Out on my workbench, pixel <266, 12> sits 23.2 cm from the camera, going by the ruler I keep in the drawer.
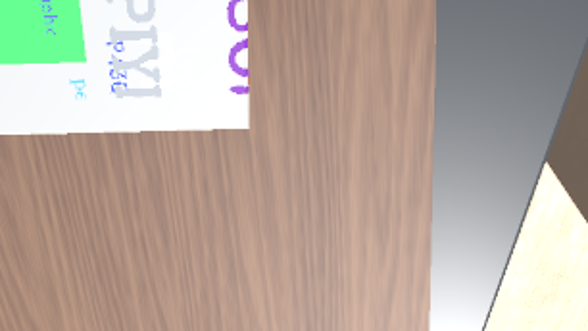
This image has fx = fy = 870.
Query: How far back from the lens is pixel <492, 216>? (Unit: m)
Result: That's 0.269 m.
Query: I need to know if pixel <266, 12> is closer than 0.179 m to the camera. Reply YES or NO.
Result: NO
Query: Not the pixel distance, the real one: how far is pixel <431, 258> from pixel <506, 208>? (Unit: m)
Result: 0.028 m
